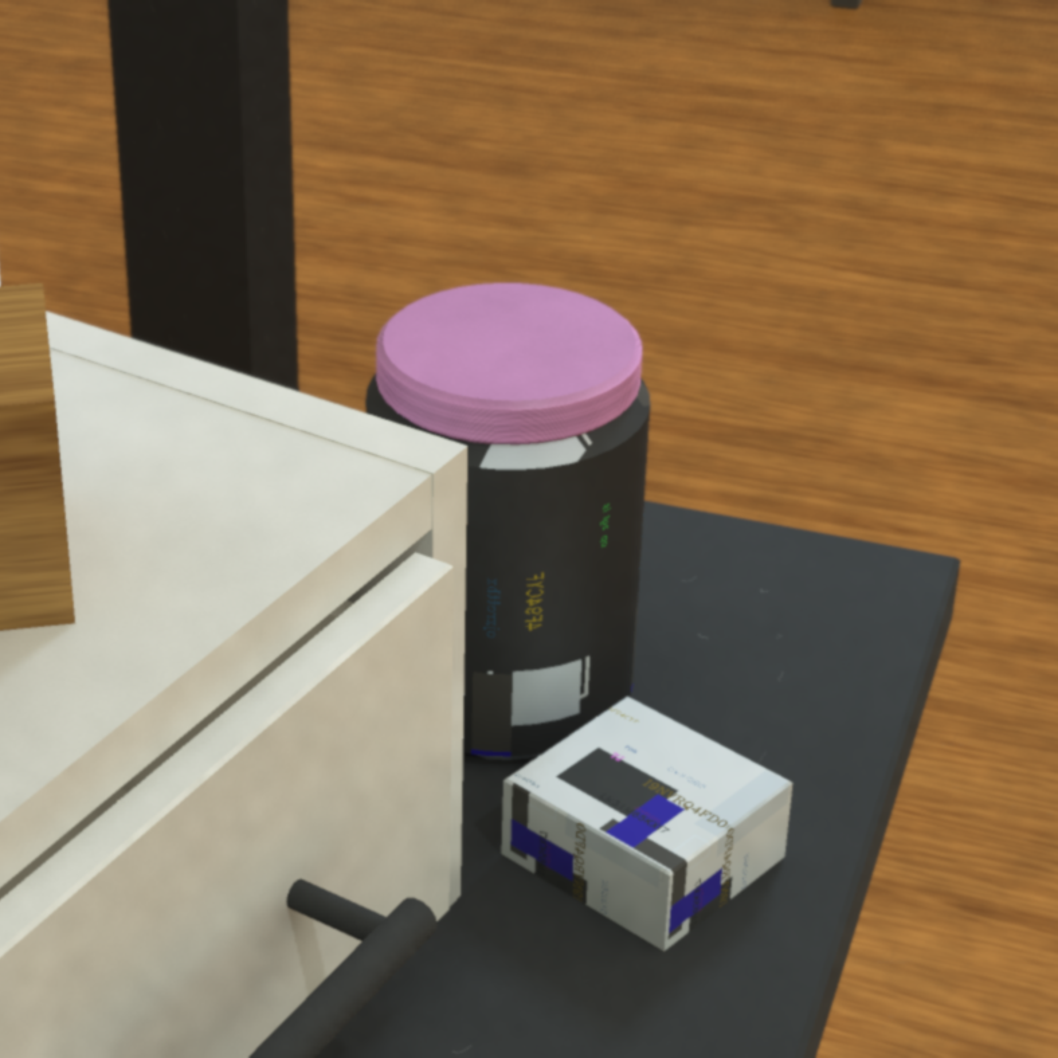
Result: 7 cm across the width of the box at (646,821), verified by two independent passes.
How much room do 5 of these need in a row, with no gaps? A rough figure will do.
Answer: Going by the figure you gave, it's 35 cm.
